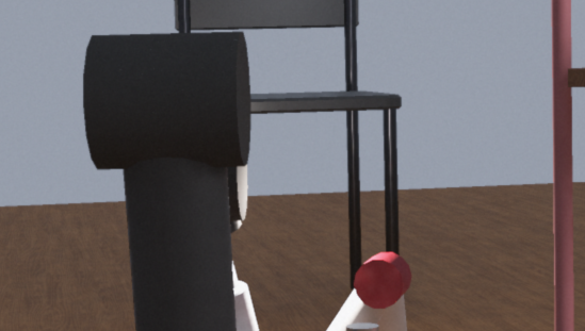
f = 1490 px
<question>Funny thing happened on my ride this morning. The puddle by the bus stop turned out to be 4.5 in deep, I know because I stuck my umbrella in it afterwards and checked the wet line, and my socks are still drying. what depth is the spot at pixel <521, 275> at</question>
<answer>142.2 in</answer>
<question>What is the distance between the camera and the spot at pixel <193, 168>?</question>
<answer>45.5 in</answer>
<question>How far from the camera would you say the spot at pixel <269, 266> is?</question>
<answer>152.6 in</answer>
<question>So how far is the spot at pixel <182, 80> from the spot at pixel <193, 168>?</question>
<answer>2.9 in</answer>
